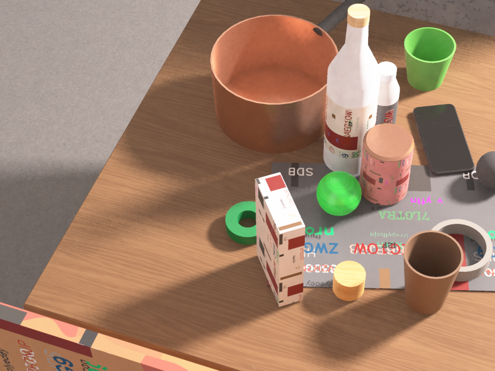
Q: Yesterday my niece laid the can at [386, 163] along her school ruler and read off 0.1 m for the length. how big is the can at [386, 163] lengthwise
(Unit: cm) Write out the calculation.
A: Real span: about 10.0 cm, as given
There's nothing to calculate: the length is 10.0 cm.
